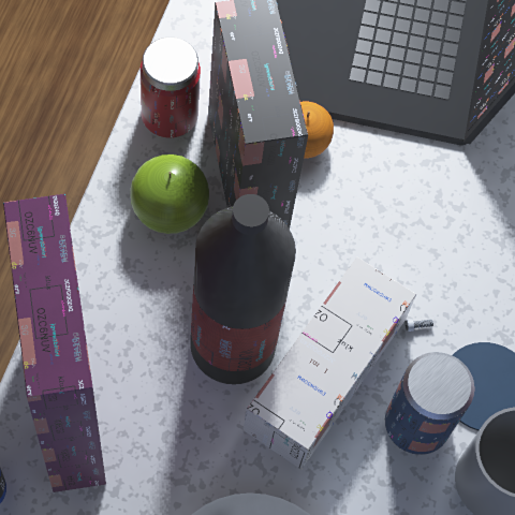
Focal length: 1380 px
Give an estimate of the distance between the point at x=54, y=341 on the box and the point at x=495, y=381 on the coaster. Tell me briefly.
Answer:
Close to 51.8 centimeters.
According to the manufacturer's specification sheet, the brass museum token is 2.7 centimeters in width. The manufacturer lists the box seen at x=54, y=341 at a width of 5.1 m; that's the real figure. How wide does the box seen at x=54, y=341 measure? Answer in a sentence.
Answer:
I think there's been a mix-up: it looks like 5.1 centimeters, not 5.1 m.
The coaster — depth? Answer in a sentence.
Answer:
It's about 139.7 centimeters away.
